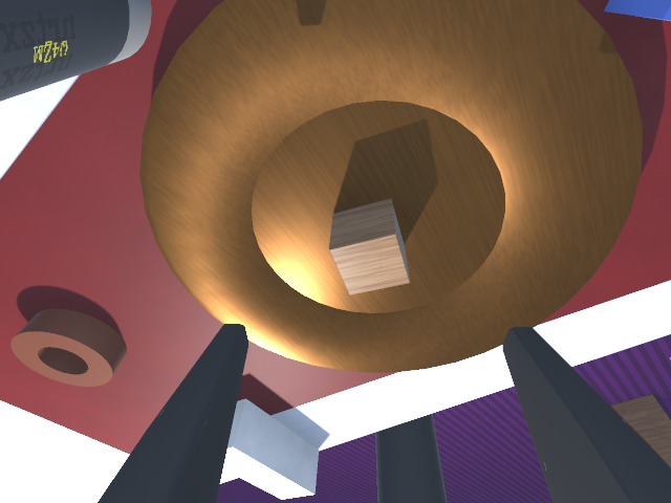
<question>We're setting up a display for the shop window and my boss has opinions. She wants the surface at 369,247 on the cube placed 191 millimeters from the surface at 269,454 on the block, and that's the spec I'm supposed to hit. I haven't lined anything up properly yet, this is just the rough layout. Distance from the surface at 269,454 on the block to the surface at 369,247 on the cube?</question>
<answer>236 millimeters</answer>
